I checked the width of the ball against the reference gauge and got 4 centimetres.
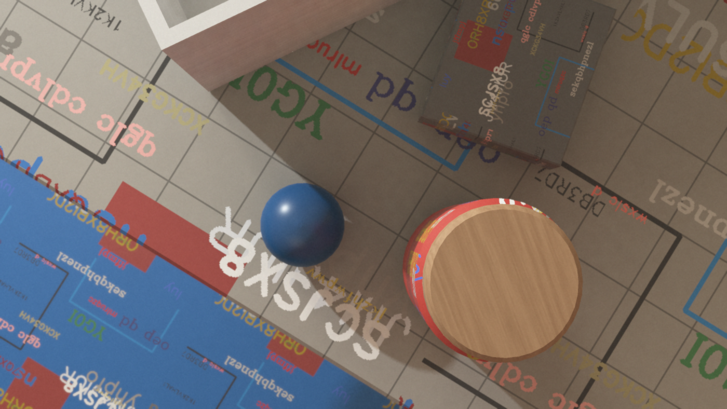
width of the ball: 4 centimetres.
